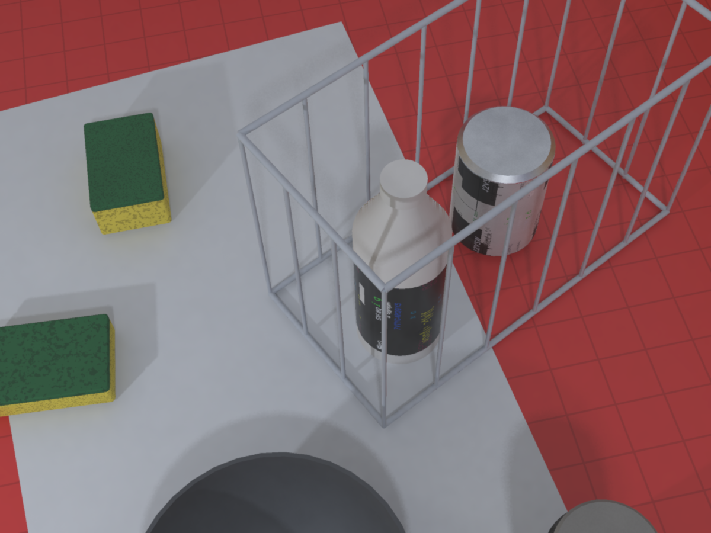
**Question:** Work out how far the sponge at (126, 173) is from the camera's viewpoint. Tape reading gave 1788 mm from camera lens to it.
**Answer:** 1788 mm.

